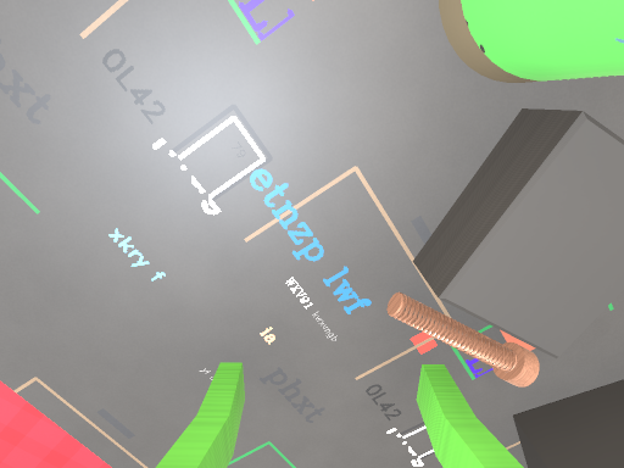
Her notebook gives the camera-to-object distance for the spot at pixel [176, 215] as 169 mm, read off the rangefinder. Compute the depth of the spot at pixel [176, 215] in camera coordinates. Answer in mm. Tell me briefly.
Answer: The depth is 169 mm.
